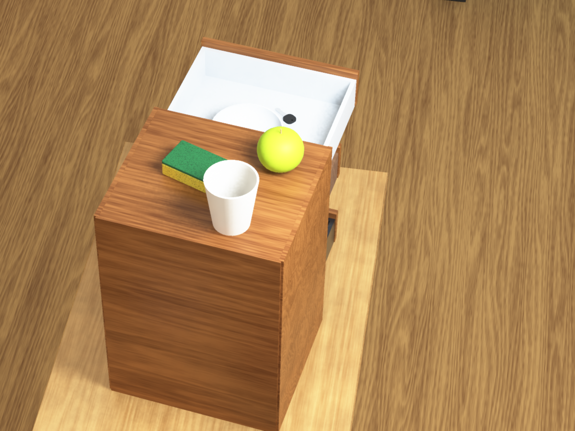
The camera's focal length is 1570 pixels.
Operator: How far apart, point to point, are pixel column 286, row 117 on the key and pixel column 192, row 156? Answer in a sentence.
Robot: The distance from pixel column 286, row 117 on the key to pixel column 192, row 156 is 0.3 m.
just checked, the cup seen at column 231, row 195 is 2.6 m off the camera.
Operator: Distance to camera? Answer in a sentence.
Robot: The depth of the cup seen at column 231, row 195 is 2.6 m.
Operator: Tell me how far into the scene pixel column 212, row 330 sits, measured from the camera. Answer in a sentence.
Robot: The distance between the lens and pixel column 212, row 330 is 2.71 m.
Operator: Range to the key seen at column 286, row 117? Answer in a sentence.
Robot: The depth of the key seen at column 286, row 117 is 2.91 m.
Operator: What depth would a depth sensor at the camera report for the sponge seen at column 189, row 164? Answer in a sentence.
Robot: Seen from the camera, the sponge seen at column 189, row 164 lies at a depth of 2.65 m.
